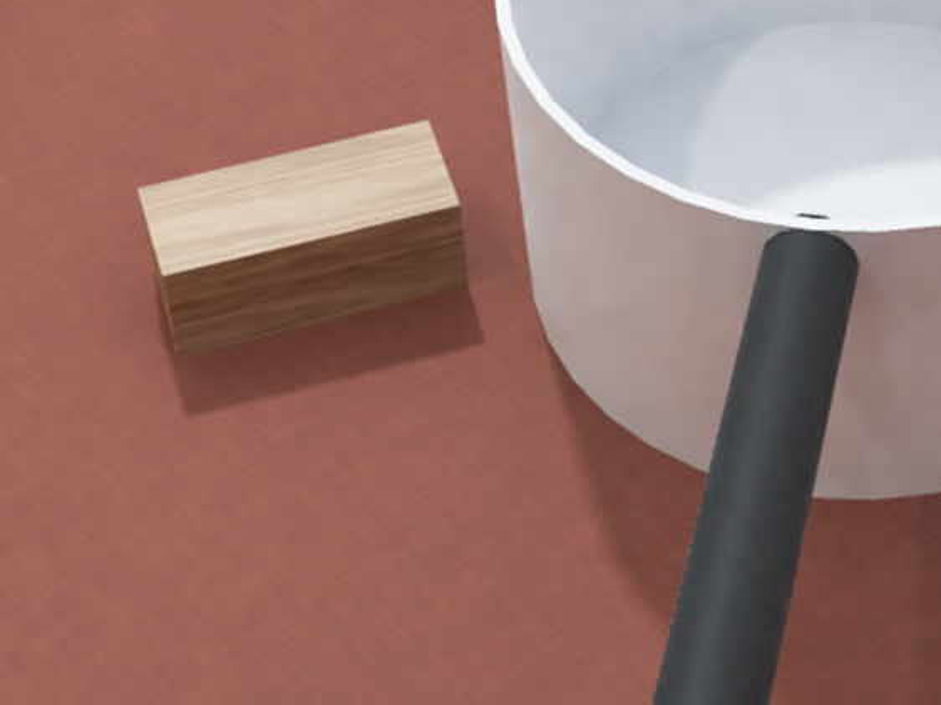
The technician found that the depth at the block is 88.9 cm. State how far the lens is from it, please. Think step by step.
Distance from the camera ≈ 88.9 cm (given)
So the depth is 88.9 cm.
